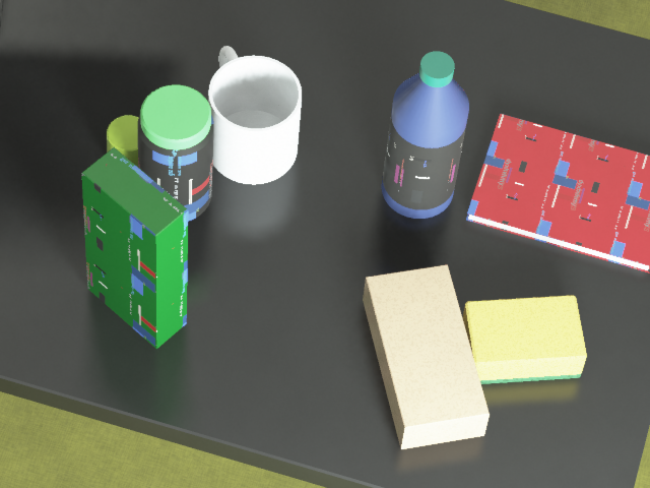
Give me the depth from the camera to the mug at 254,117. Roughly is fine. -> Estimated at 229 centimetres.
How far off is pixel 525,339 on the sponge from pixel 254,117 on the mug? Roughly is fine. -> It's about 36 centimetres.
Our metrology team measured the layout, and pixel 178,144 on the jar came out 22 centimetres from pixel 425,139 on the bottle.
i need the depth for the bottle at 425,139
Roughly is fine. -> 213 centimetres from the camera.
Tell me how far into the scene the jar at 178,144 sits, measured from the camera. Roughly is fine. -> The depth is 211 centimetres.
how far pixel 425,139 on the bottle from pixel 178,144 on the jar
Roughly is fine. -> Straight line: 22 centimetres.
